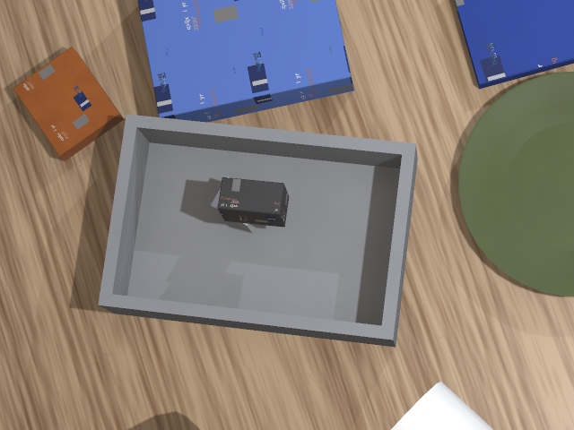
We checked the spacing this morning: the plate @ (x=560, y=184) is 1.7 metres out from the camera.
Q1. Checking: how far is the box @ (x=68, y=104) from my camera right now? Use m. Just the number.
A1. 1.7

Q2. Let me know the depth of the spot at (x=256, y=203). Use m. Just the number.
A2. 1.6

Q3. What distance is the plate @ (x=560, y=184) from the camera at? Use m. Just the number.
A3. 1.7

